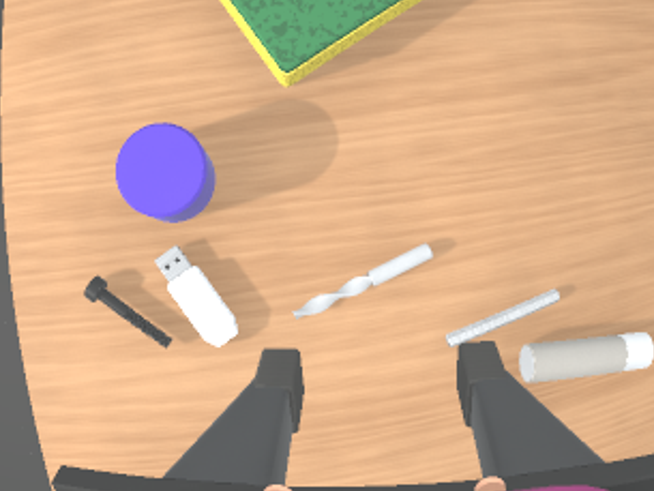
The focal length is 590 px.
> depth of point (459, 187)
The camera is 10.3 inches from point (459, 187).
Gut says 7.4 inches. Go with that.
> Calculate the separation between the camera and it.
Roughly 10.3 inches.
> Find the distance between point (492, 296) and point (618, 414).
It's about 3.8 inches.
